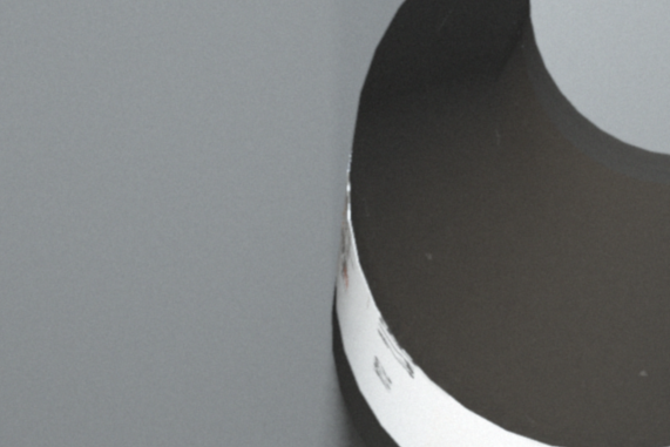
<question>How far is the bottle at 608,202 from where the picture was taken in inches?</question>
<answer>About 24.4 inches</answer>
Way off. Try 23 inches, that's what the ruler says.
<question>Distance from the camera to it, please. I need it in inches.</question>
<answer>23 inches</answer>
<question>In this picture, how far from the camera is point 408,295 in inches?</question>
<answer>About 25 inches</answer>
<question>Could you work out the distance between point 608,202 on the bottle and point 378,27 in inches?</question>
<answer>About 7.6 inches</answer>
